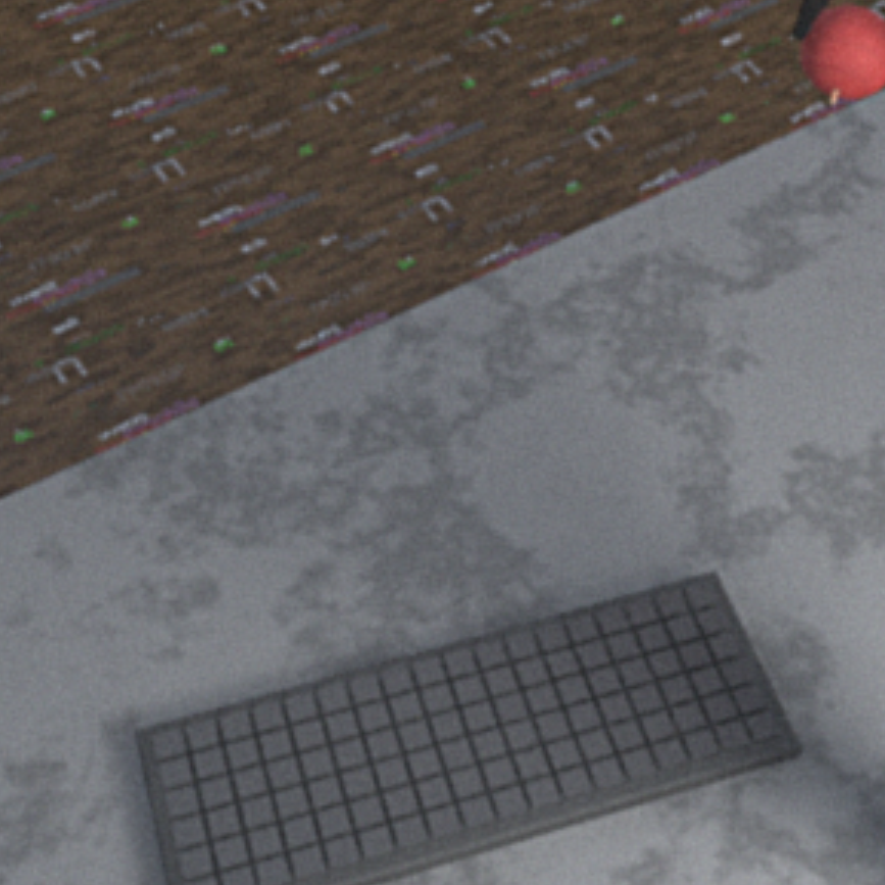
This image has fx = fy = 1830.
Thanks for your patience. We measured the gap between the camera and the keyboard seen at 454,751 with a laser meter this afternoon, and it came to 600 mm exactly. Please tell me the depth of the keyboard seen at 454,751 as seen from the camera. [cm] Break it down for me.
Depth = 60.0 cm (as stated)
So the depth is 60.0 cm.
